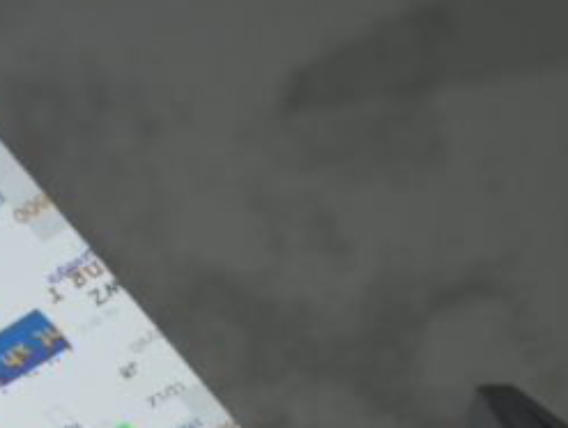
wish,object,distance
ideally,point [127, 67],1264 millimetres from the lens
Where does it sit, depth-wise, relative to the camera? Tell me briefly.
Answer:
Somewhere near 149 millimetres.
